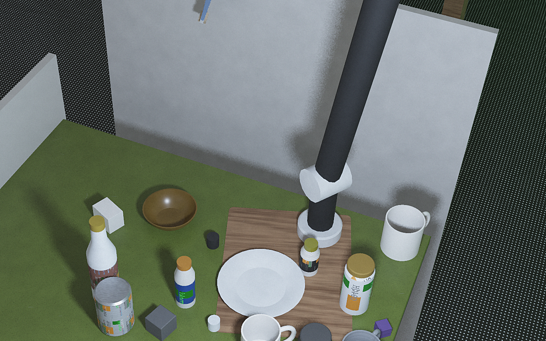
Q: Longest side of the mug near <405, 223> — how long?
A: I'd put the mug near <405, 223> at 13 cm.
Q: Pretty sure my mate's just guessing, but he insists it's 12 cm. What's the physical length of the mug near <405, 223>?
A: Roughly 13 cm.
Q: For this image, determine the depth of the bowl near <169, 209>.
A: 202 cm or so.
